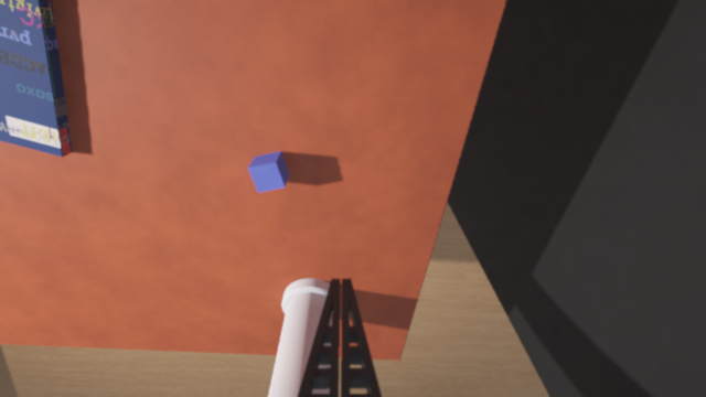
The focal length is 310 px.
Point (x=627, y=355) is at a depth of 0.44 meters.
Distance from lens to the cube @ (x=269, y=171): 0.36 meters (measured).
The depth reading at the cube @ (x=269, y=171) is 0.36 meters.
